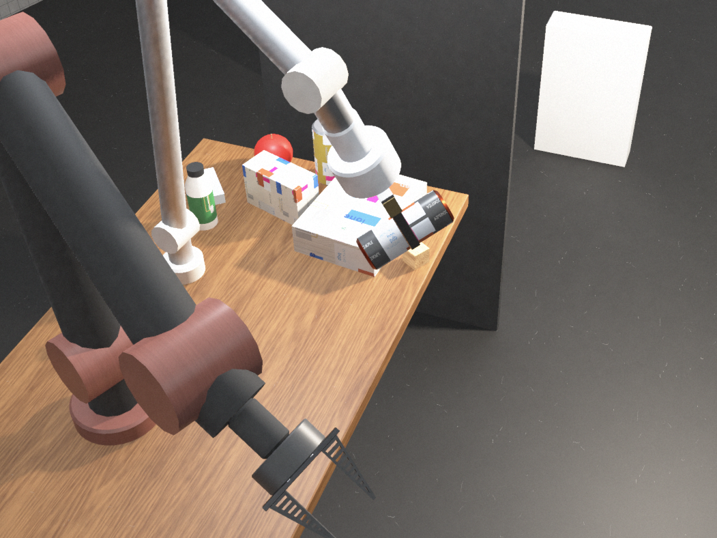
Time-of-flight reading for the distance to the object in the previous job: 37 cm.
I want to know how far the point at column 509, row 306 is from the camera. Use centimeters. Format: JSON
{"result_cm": 253.3}
